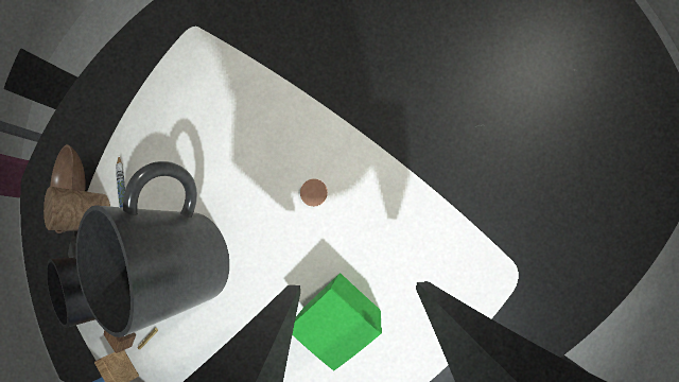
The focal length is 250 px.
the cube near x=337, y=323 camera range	13 cm
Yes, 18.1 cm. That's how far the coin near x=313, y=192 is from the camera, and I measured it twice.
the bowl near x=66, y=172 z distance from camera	23 cm
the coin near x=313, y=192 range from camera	18.1 cm
